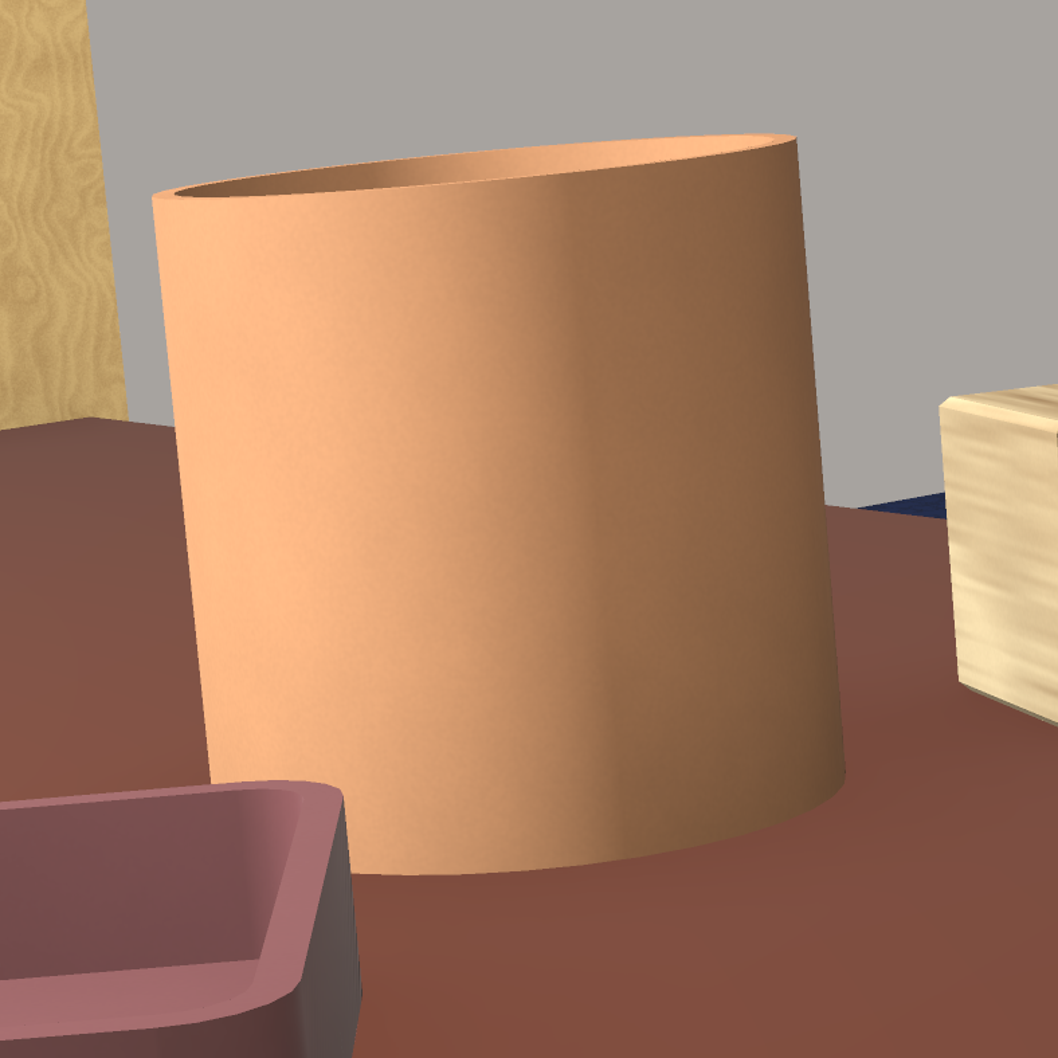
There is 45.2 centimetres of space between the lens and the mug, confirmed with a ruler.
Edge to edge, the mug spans 8.1 centimetres.
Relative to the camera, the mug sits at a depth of 45.2 centimetres.
